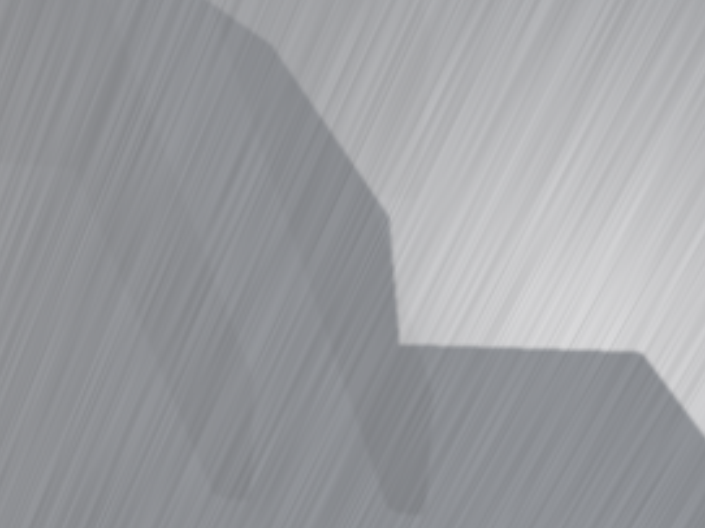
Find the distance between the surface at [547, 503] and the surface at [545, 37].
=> 0.056 meters
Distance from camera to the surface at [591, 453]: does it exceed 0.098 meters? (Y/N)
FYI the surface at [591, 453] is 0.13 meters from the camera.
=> Y
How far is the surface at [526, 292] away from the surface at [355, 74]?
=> 0.032 meters
